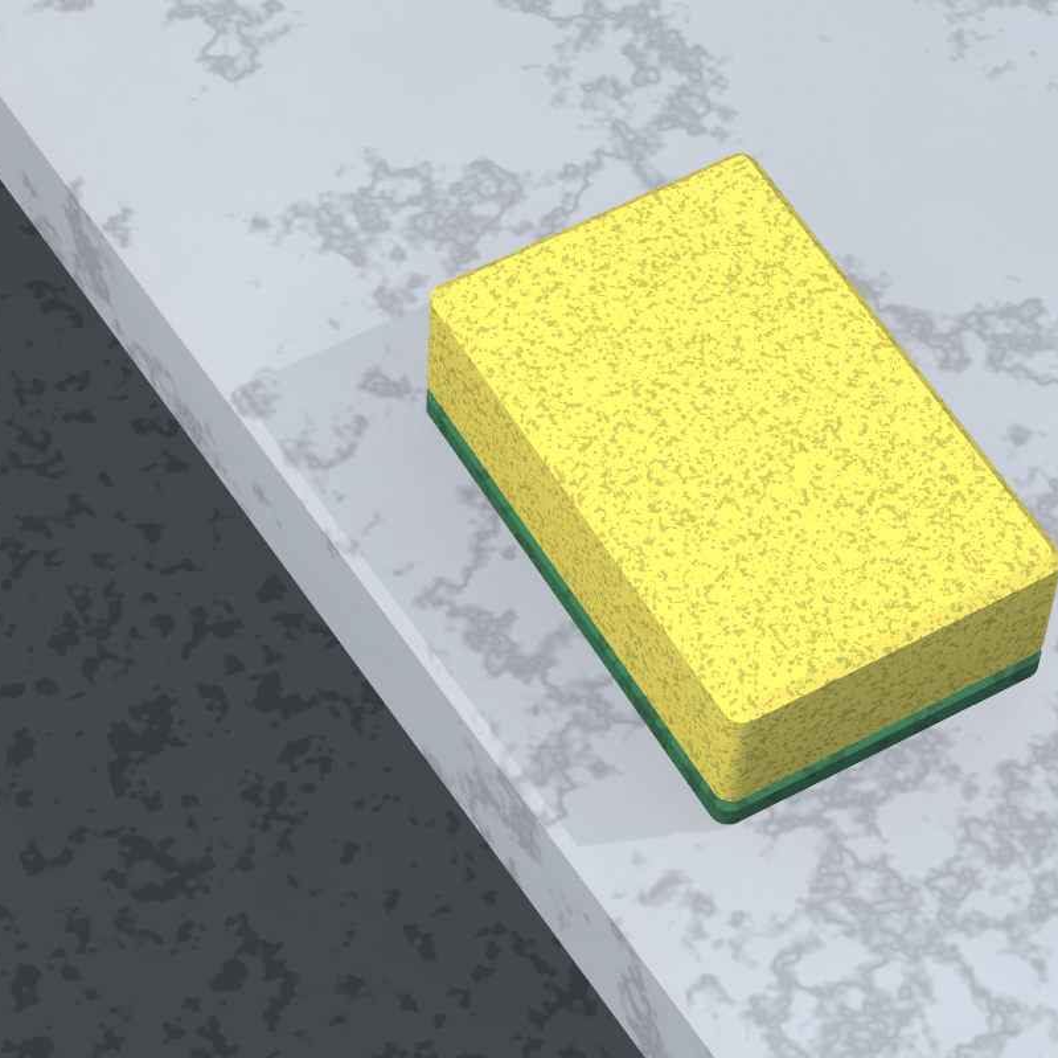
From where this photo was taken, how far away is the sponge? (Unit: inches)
About 28.5 inches
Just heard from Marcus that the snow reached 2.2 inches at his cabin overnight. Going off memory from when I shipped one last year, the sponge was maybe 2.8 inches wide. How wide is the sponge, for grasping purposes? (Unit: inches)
About 2.7 inches
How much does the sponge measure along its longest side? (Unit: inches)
About 3.9 inches
